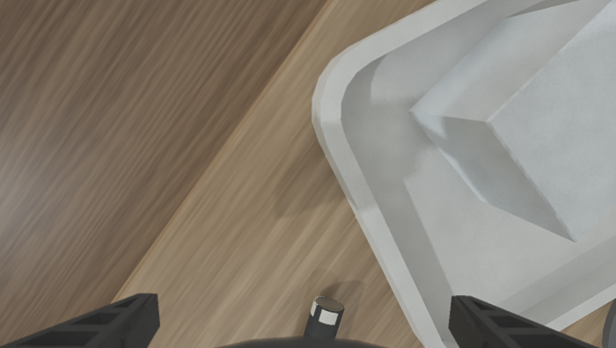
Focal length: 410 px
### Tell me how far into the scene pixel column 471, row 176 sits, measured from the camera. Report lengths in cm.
17

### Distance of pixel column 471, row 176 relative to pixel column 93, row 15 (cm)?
76

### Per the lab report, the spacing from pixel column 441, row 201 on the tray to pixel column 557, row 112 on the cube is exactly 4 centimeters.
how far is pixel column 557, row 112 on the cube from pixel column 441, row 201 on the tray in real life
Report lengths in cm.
4

